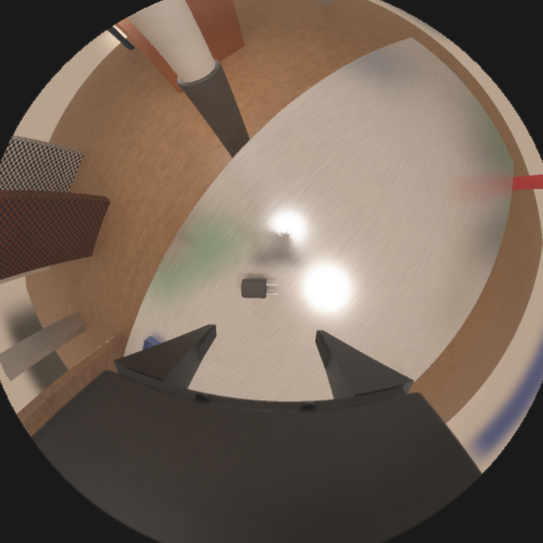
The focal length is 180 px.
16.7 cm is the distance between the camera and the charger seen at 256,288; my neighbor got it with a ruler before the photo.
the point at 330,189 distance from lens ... 16.1 cm
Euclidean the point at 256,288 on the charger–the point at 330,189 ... 12.1 cm
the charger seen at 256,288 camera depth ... 16.7 cm
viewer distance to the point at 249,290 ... 16.8 cm
